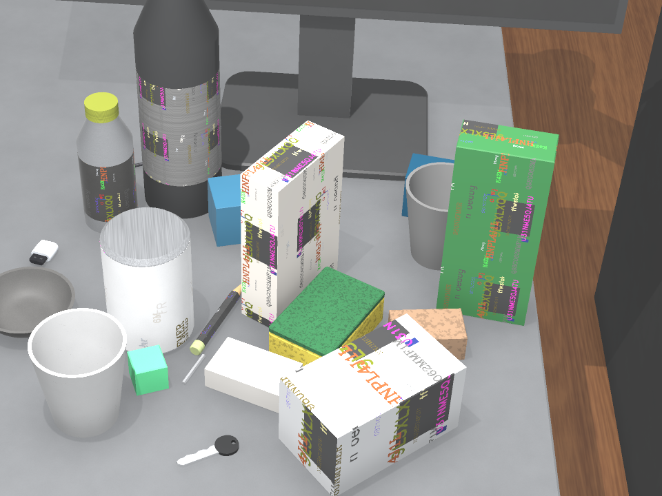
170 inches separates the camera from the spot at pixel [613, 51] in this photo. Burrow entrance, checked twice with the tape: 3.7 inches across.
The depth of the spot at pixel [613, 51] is 170 inches.
